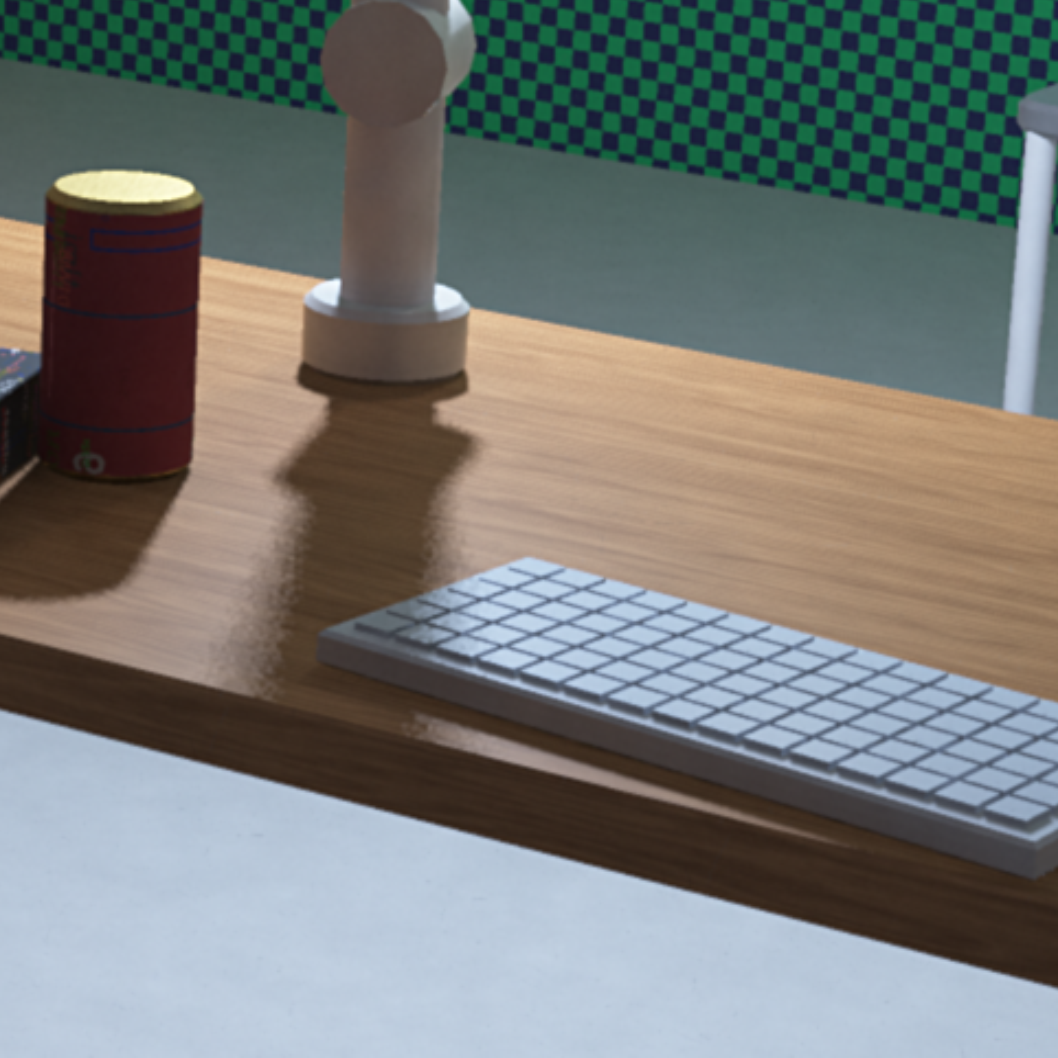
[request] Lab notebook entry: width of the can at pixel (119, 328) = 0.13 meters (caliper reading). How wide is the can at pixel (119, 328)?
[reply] 0.13 meters
